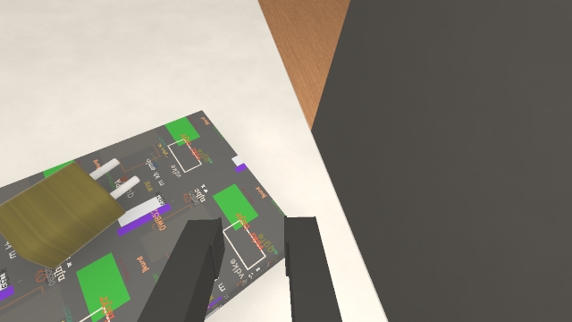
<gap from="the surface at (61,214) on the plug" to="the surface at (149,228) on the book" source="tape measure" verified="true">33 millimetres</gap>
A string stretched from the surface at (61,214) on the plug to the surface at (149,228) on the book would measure 33 millimetres.
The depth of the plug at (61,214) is 97 millimetres.
